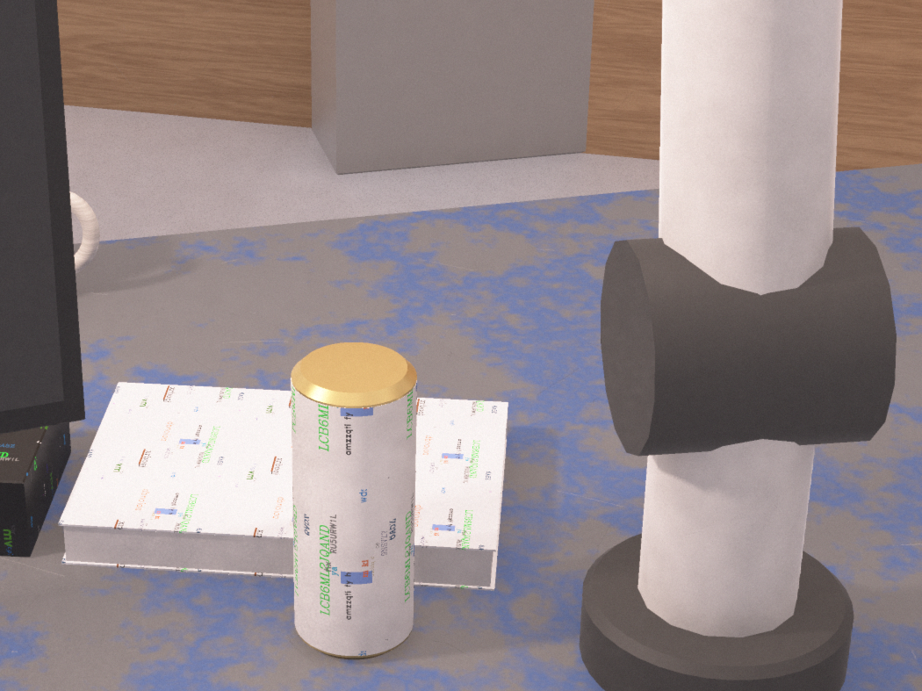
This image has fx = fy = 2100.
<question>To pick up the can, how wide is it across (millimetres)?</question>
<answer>About 52 mm.</answer>
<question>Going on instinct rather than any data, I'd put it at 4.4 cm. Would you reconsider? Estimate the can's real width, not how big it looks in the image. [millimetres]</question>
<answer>52 mm or so.</answer>
